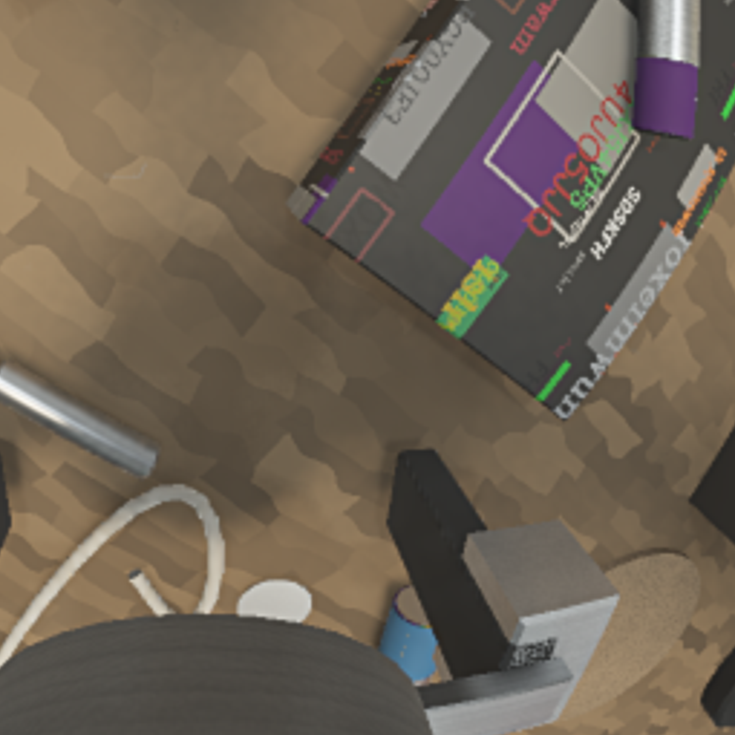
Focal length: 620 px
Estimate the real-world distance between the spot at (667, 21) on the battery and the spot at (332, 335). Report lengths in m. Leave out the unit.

0.107

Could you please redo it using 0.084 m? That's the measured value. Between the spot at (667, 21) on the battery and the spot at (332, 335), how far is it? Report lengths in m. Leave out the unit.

0.084

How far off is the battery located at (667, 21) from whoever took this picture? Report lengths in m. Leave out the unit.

0.083

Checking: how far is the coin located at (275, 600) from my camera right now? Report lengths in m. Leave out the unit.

0.145

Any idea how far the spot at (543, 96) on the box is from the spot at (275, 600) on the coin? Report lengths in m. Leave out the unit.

0.123

